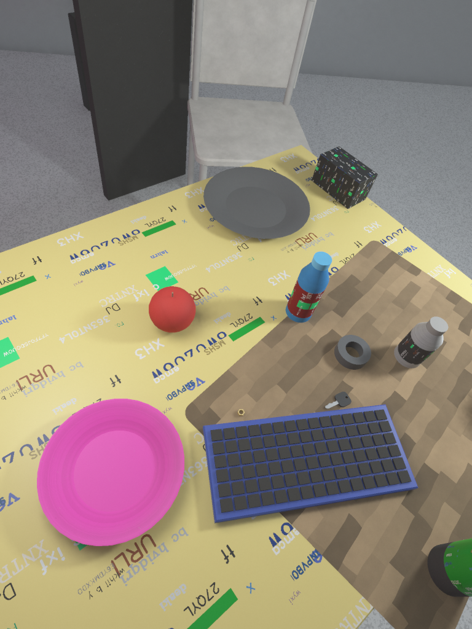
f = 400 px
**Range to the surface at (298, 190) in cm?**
93.9

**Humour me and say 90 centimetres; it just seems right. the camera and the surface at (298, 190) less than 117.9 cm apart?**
Yes

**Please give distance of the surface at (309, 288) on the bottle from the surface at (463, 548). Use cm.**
40.3

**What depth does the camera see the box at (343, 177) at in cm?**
92.1

